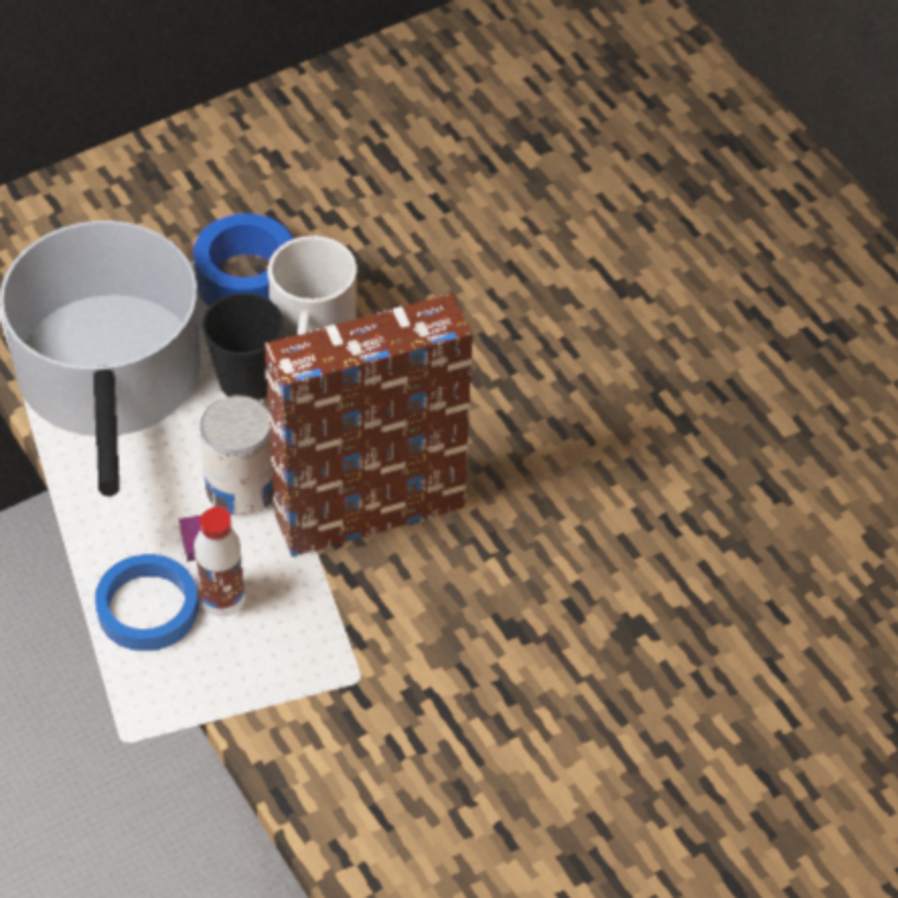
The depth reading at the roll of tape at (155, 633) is 2.35 metres.
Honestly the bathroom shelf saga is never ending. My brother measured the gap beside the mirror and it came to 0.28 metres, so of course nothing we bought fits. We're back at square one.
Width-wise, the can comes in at 0.07 metres.
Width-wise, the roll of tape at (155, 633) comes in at 0.1 metres.
